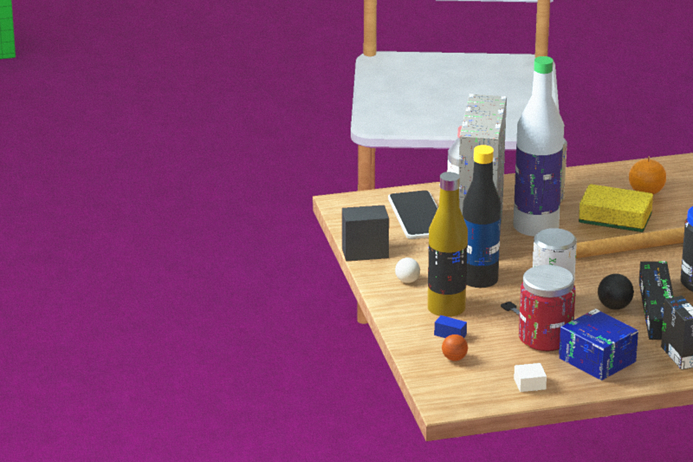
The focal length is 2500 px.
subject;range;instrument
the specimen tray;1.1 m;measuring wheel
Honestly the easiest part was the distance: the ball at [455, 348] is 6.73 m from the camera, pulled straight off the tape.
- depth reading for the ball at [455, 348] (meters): 6.73
